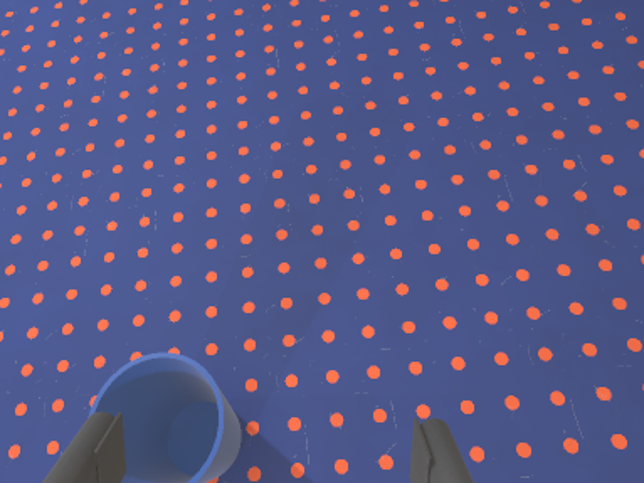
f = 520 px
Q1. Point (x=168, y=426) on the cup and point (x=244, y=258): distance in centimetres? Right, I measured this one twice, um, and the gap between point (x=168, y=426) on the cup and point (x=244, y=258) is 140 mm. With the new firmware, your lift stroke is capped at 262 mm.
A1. 14

